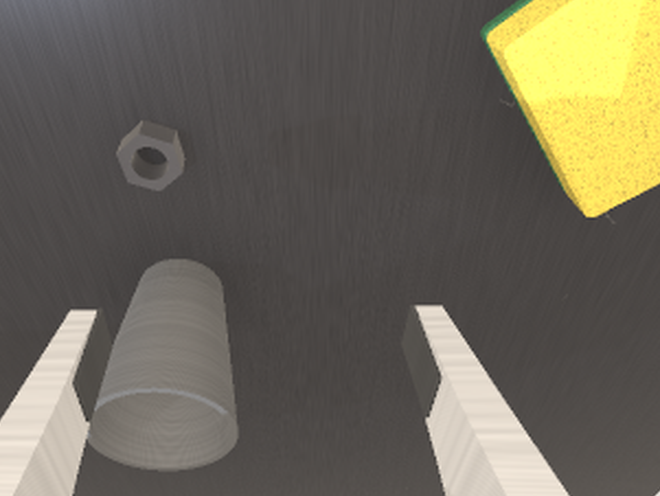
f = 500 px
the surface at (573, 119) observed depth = 0.216 m.
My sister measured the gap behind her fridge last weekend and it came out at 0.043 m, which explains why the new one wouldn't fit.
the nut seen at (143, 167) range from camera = 0.225 m.
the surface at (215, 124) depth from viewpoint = 0.223 m.
